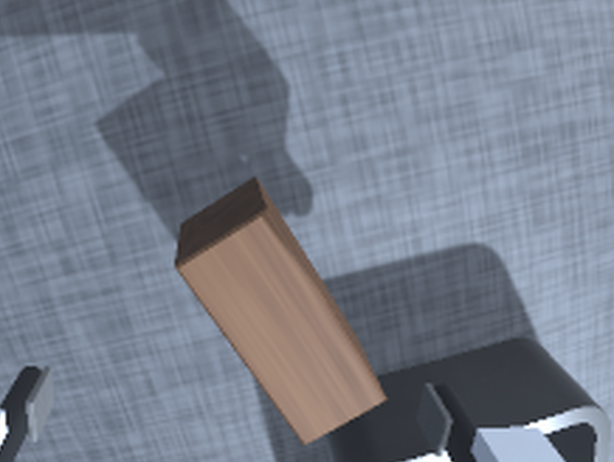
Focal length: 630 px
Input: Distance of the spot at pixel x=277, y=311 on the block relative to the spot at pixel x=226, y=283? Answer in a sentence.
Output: The vector from the spot at pixel x=277, y=311 on the block to the spot at pixel x=226, y=283 has a length of 1.8 cm.
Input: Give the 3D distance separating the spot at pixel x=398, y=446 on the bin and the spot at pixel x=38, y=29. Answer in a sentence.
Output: From the spot at pixel x=398, y=446 on the bin to the spot at pixel x=38, y=29 it is 19 cm.
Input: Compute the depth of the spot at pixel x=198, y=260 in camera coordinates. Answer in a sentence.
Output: The distance from the camera to the spot at pixel x=198, y=260 is 17.6 cm.
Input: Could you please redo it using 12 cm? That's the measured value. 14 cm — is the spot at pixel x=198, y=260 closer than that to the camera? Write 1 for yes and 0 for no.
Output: 1
